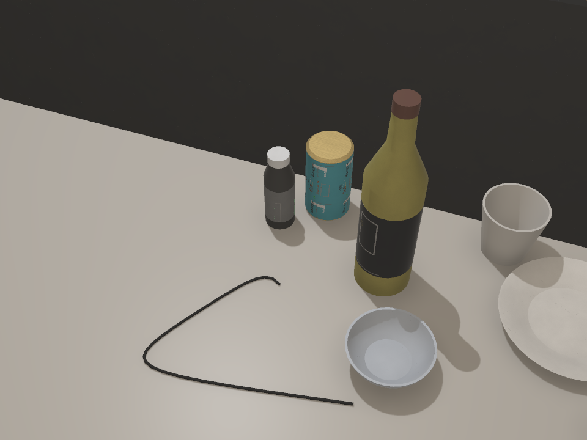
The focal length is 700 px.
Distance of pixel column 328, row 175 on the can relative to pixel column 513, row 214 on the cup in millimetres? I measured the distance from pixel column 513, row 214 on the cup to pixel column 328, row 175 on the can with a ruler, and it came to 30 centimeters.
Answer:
300
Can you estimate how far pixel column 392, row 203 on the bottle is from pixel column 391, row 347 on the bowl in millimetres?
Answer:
216
